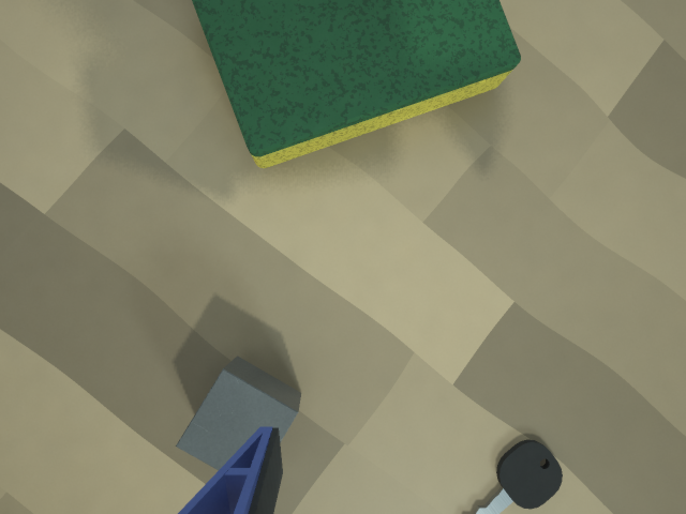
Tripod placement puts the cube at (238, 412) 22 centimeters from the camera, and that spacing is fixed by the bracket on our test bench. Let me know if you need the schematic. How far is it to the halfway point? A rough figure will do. 11 centimeters
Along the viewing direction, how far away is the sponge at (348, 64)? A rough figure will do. approx. 24 centimeters
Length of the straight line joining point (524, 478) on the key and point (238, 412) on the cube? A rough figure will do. approx. 16 centimeters
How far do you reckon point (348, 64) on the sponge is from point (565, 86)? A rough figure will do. approx. 13 centimeters
